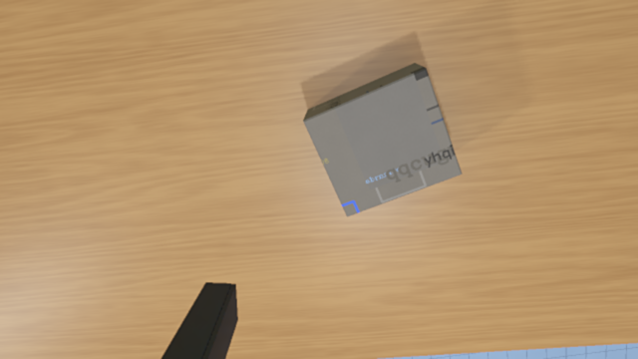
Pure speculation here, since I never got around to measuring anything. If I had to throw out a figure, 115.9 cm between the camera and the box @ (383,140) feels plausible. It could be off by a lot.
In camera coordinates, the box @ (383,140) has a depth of 21.1 cm.
